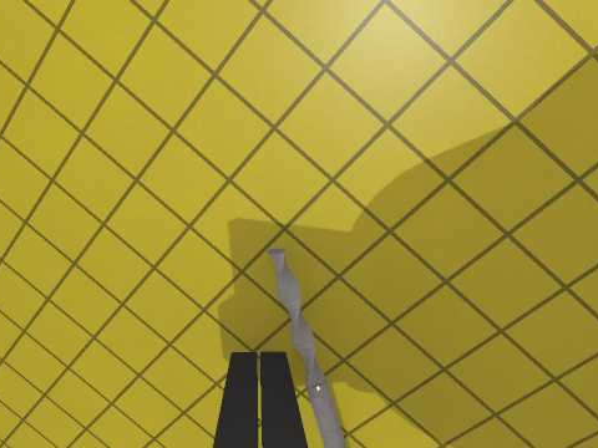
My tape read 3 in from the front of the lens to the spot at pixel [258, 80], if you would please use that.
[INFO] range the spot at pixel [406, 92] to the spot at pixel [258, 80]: 0.7 in
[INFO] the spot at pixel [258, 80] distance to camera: 3 in
